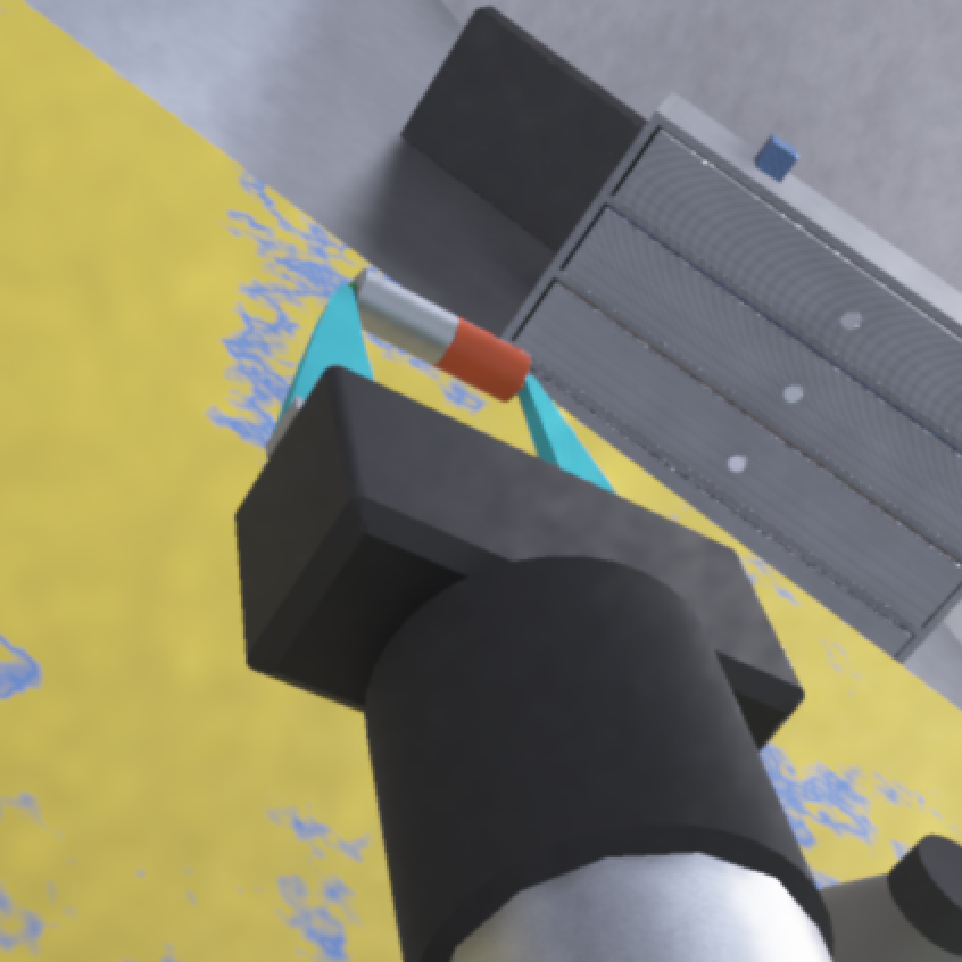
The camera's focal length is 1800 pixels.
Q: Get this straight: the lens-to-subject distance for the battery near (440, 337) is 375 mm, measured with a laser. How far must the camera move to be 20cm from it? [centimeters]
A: 17.5cm.
